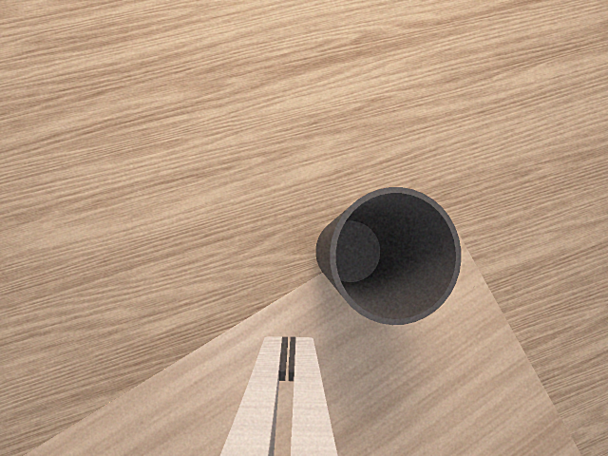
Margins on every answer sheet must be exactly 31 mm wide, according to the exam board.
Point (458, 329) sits 327 mm from the camera.
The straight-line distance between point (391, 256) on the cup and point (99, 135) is 209 mm.
